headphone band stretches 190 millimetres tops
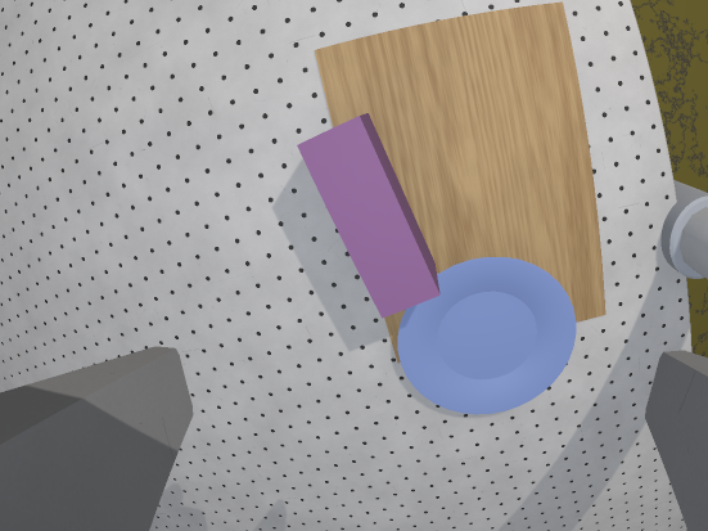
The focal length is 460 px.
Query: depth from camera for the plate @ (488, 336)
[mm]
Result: Close to 443mm.
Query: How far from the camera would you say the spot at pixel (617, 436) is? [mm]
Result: Looks like 483mm.
